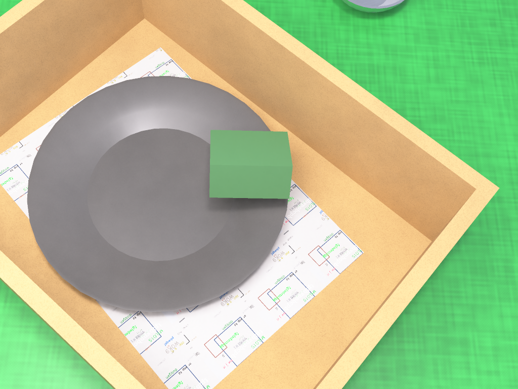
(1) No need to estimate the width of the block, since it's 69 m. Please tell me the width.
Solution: Roughly 69 millimetres. The 69 m figure must have the wrong number or unit.
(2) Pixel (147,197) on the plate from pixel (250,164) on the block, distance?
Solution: 116 millimetres.
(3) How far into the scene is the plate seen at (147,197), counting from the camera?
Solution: 622 millimetres.
